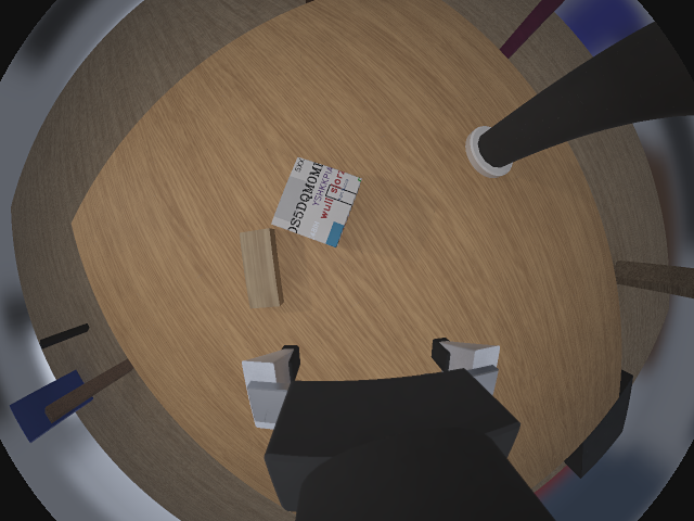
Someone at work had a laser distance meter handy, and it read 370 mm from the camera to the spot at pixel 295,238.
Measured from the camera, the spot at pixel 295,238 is 370 mm away.
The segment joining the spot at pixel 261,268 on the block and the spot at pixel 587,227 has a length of 714 mm.
